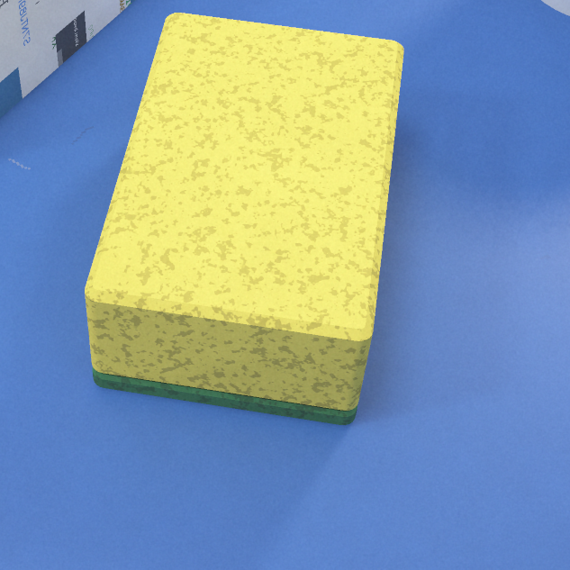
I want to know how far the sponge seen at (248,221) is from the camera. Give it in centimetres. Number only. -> 30.7
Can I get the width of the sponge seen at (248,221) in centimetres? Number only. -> 6.8
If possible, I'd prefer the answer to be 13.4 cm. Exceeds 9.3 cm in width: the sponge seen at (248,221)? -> No.
